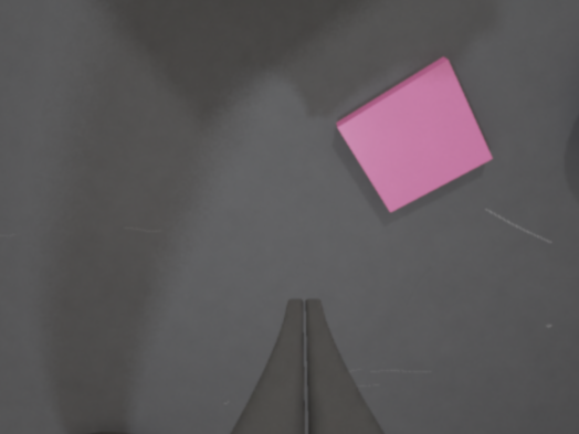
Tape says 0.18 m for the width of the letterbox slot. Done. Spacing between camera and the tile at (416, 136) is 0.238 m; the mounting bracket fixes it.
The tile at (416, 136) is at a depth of 0.238 m.
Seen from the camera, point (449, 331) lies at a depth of 0.323 m.
